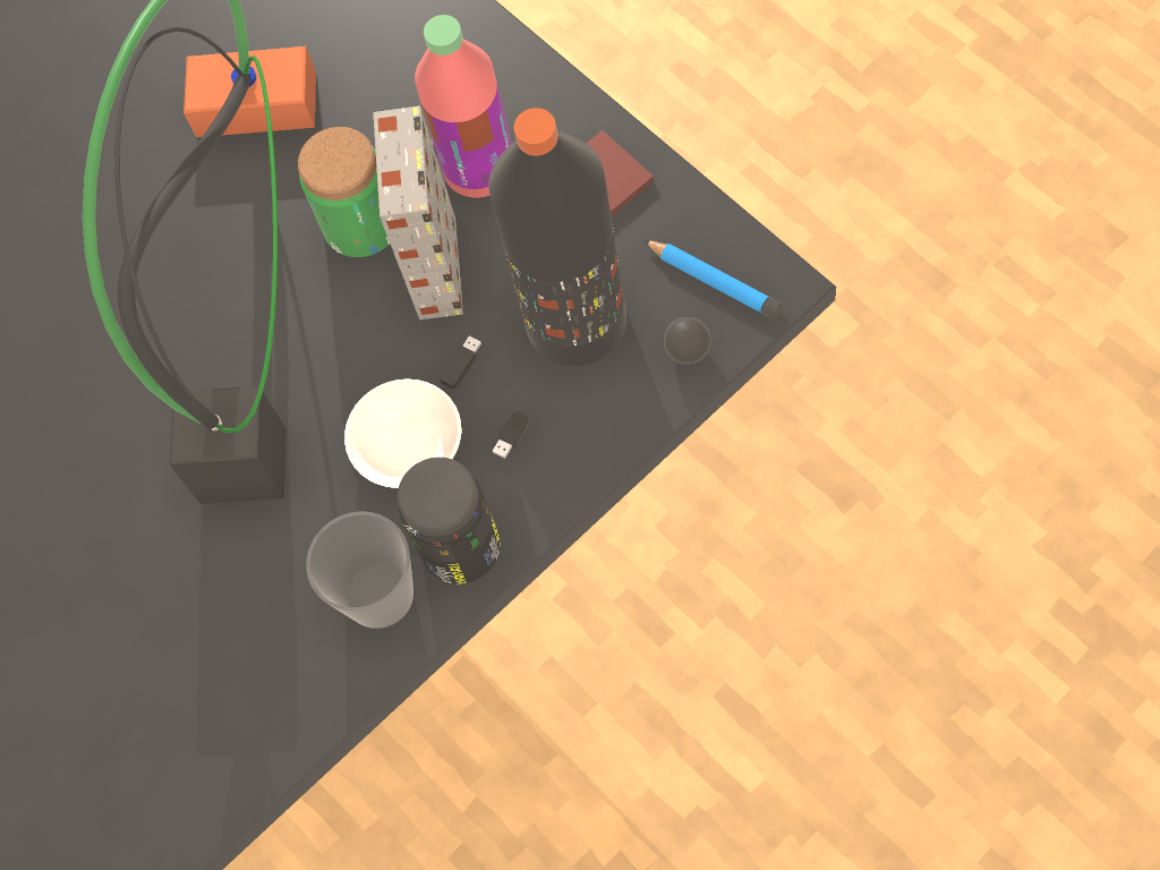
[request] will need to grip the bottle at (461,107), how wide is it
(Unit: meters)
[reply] 0.06 metres.
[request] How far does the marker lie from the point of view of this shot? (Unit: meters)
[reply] 1.6 metres.
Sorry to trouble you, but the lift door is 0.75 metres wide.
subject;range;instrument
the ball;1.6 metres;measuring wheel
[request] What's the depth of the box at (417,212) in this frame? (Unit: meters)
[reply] 1.5 metres.
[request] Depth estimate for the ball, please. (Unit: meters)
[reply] 1.6 metres.
